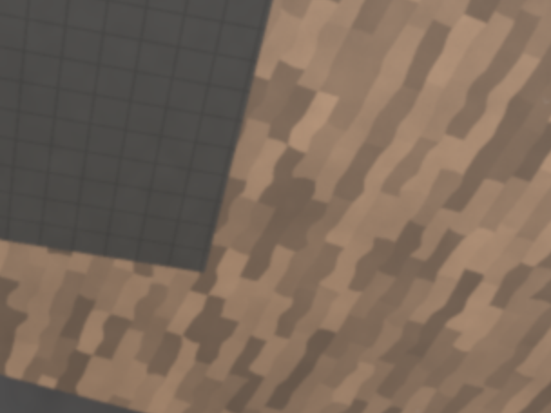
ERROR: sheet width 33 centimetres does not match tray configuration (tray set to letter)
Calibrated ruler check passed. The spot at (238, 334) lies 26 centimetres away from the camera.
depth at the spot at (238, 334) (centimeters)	26
